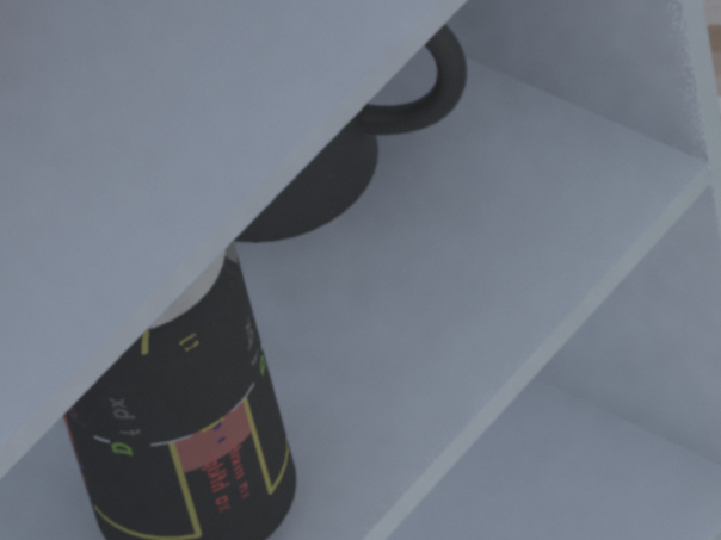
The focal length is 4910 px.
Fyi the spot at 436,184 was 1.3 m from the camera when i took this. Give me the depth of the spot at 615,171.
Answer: 1.29 m.
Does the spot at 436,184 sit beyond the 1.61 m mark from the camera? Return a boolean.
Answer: false
